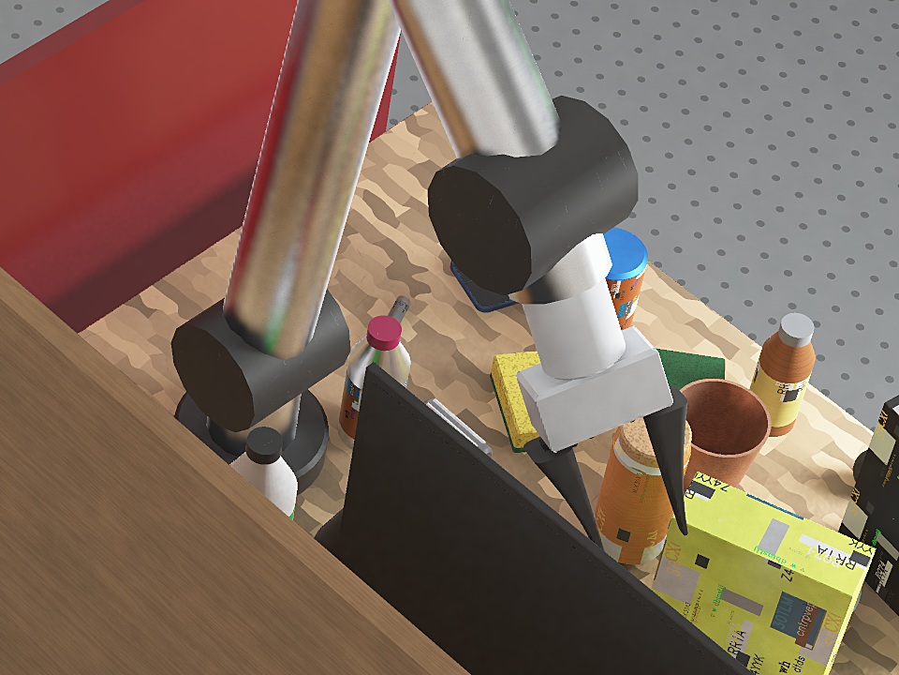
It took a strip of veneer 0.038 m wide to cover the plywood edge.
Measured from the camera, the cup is 2.8 m away.
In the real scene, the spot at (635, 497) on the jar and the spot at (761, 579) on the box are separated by 0.2 m, point to point.
